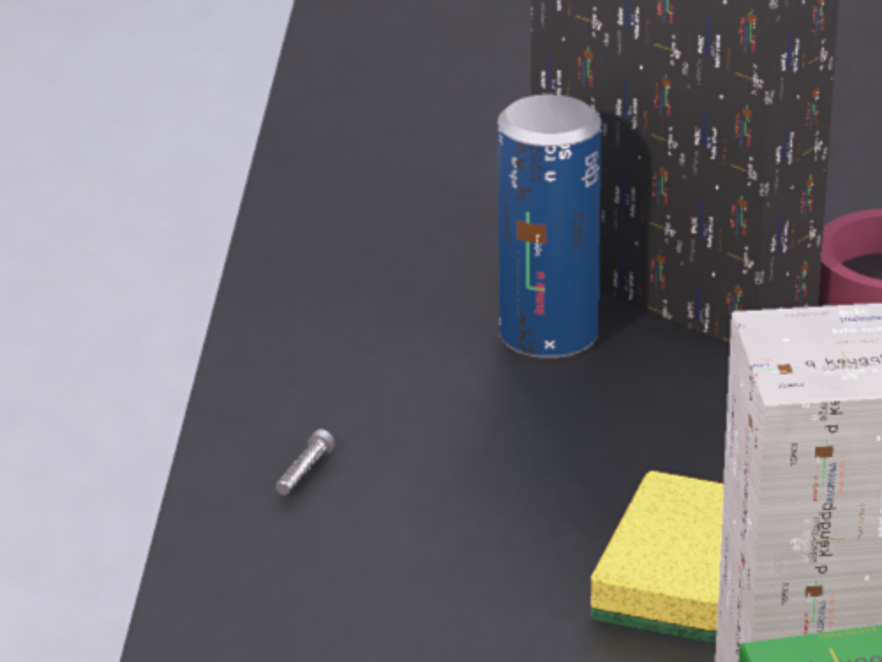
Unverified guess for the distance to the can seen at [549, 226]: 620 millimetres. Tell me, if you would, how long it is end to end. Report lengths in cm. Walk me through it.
Depth ≈ 146.6 cm
Endpoints: (549, 96), (549, 359)
Apparent span = 359 - 96 = 263 px
Focal length ≈ 2800 px
Actual span = depth * apparent span / focal length = 146.6 * 263 / 2800 = 13.8 cm
